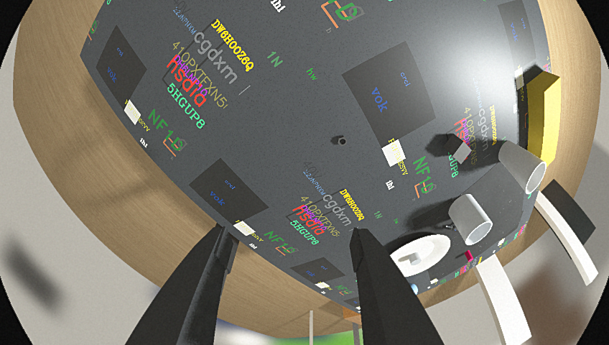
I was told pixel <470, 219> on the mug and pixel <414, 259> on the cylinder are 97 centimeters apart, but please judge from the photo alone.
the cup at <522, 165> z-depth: 21.1 centimeters
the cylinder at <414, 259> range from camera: 43.2 centimeters
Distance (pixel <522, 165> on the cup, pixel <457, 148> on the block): 16.7 centimeters
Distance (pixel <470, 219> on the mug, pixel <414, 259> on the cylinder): 19.3 centimeters
